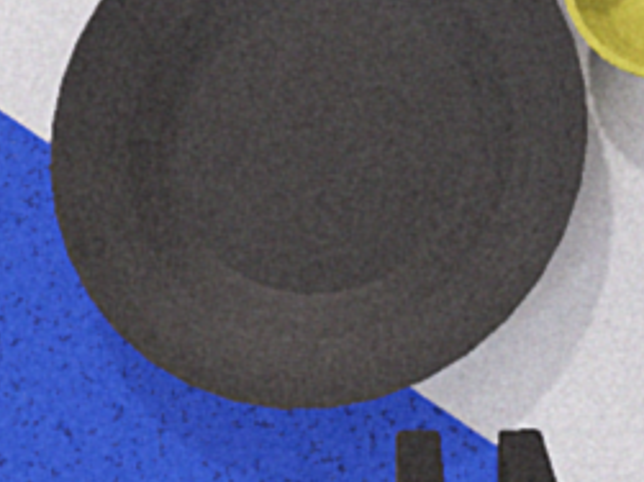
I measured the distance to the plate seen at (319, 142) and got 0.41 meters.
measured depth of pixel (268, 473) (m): 0.39
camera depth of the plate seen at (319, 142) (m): 0.41
